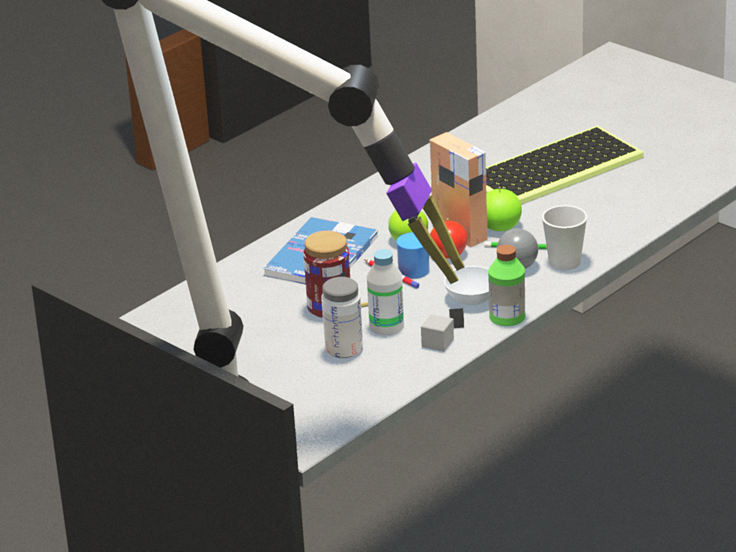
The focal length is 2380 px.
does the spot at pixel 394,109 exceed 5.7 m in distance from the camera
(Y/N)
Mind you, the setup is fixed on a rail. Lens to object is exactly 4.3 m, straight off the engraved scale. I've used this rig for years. N
